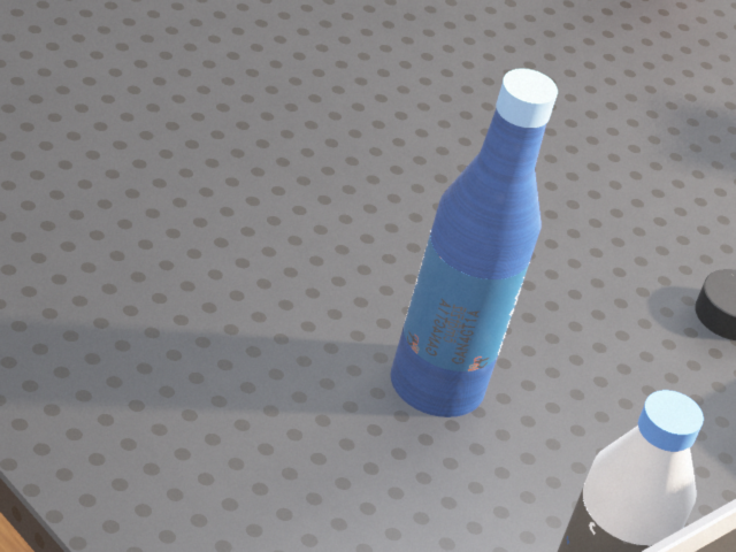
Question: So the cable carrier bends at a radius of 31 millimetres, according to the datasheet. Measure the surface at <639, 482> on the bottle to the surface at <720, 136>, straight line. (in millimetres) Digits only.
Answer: 538

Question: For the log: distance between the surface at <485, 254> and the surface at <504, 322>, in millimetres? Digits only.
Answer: 64

